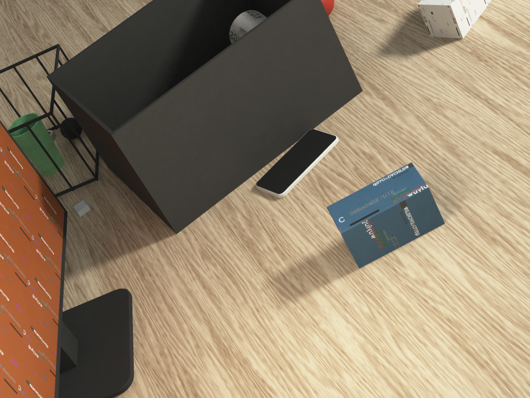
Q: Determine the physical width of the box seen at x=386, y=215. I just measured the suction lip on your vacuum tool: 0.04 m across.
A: 0.14 m, roughly.
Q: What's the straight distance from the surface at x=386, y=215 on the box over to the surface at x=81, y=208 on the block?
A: approx 0.66 m
